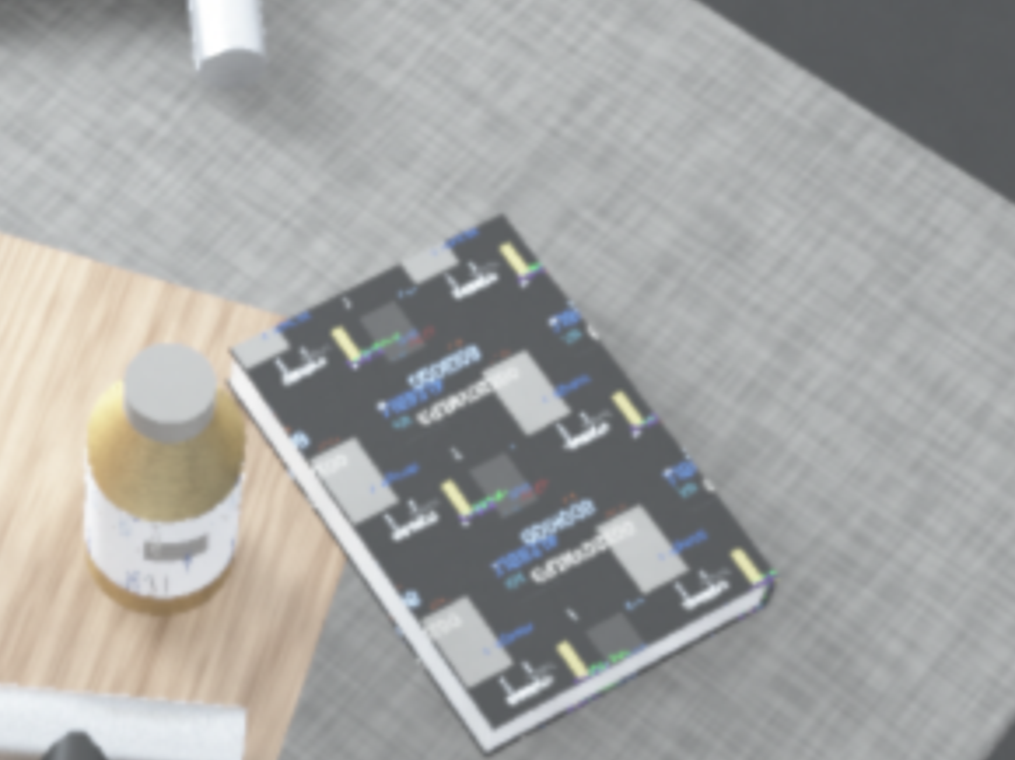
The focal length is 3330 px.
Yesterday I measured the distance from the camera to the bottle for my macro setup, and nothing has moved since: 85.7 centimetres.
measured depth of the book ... 91.5 centimetres
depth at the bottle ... 85.7 centimetres
